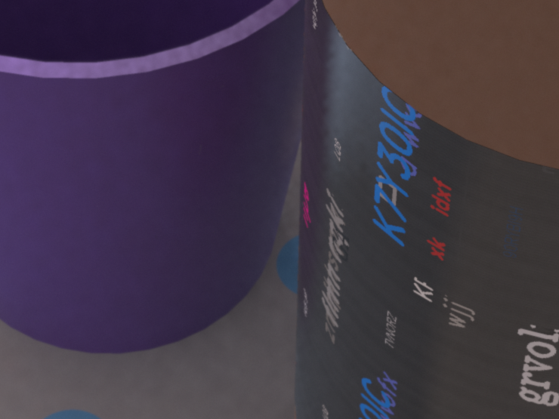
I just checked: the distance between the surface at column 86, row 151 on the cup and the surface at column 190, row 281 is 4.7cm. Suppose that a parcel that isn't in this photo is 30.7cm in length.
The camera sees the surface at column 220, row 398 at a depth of 36.5cm.
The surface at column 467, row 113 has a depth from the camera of 23cm.
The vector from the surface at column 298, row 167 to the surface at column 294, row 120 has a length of 5.3cm.
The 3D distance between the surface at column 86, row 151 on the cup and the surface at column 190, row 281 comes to 4.7cm.
